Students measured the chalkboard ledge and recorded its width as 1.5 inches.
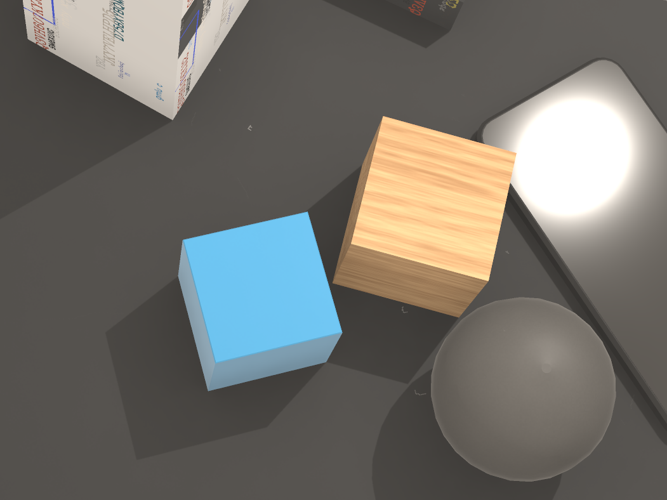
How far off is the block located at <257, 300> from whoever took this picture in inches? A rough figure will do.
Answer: 22 inches
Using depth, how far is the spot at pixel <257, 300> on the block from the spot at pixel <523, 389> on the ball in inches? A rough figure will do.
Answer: 4 inches
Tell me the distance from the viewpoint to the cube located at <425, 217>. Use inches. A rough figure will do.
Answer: 22 inches
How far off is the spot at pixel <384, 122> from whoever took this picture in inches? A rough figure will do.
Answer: 22 inches
